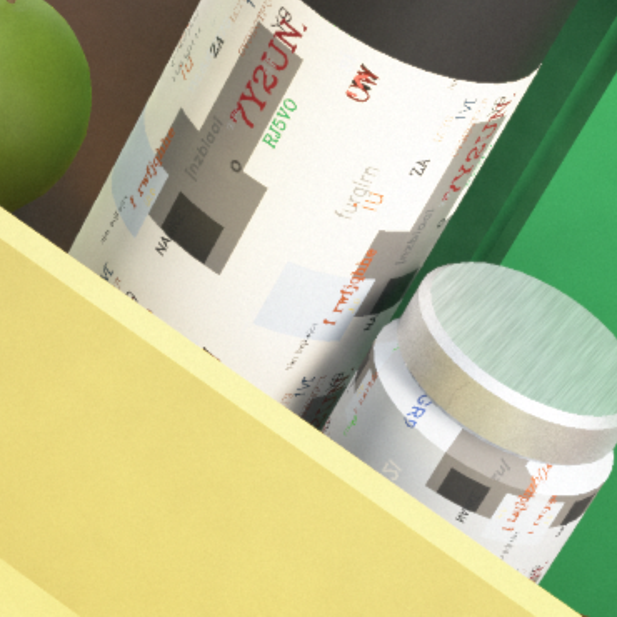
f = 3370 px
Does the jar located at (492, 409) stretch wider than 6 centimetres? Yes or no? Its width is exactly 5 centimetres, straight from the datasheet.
no
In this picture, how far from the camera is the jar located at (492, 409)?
Depth: 61 centimetres.
